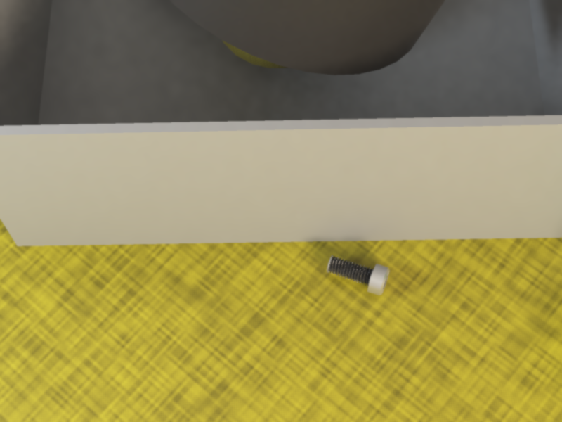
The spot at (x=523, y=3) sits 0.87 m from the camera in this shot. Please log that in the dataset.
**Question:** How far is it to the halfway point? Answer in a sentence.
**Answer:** It works out to 0.435 m.

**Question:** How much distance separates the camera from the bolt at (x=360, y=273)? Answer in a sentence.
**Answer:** That's 0.757 m.

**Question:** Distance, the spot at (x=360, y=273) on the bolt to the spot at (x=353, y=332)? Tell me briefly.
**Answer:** 0.042 m

